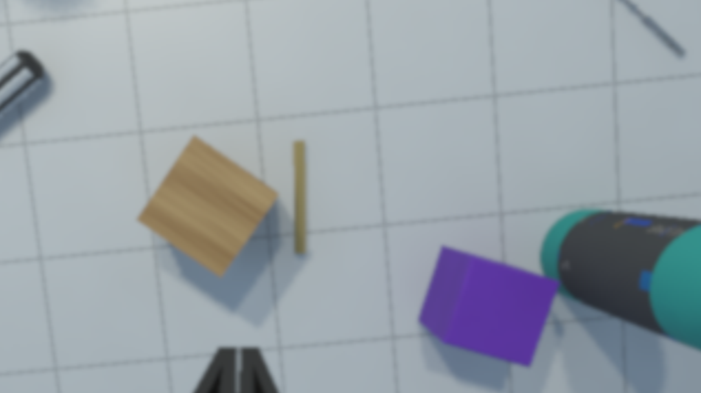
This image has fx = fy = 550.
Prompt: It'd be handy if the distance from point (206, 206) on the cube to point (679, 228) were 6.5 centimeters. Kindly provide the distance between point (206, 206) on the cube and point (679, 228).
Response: 16.9 centimeters

